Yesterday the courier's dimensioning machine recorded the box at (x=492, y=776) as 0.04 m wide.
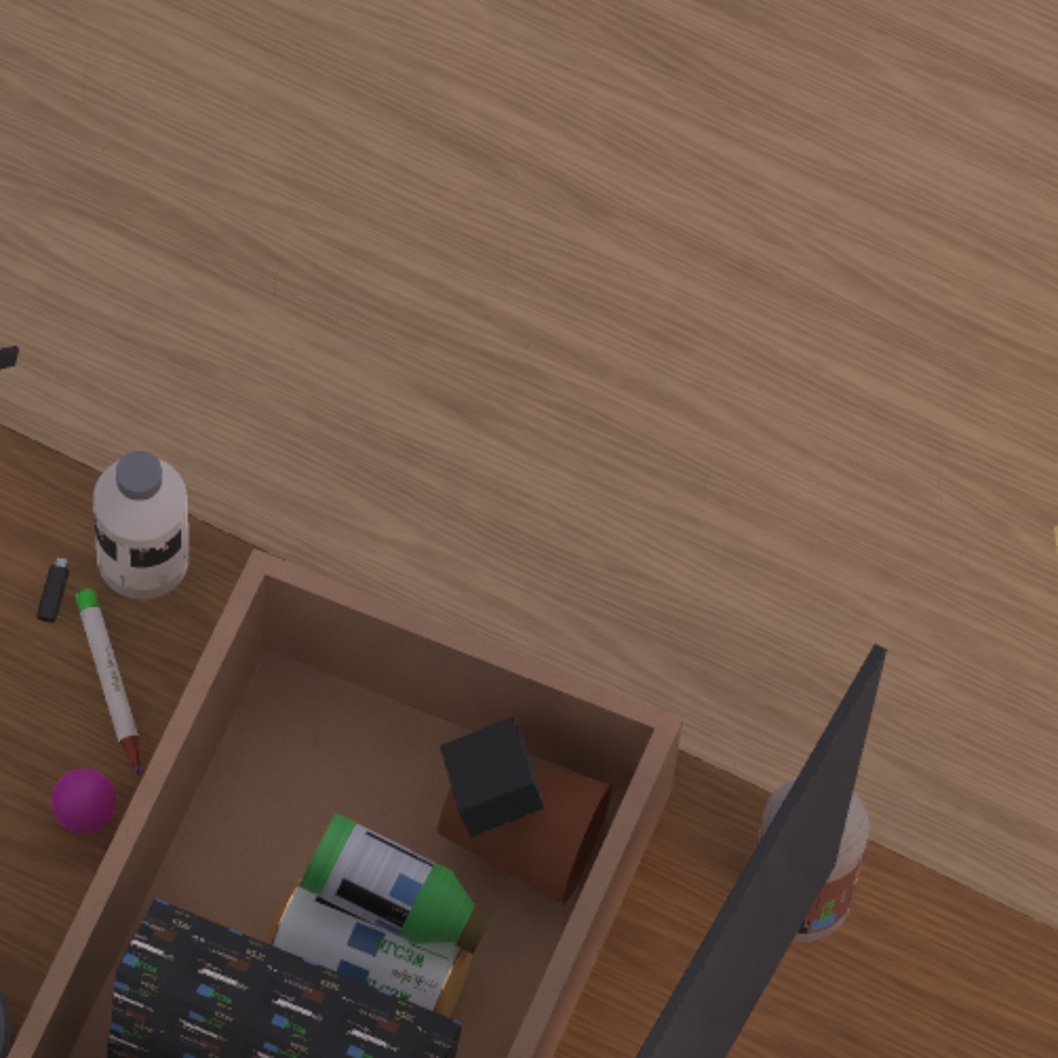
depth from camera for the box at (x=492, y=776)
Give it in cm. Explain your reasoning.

Actual size = 4.0 cm (given)
Endpoints: (453, 792), (530, 762)
Size in pixels = √((530 − 453)² + (792 − 762)²) = 83 px
Focal length ≈ 5740 px
Depth = focal length × actual size / size in pixels = 5740 × 4.0 / 83 = 276.6 cm
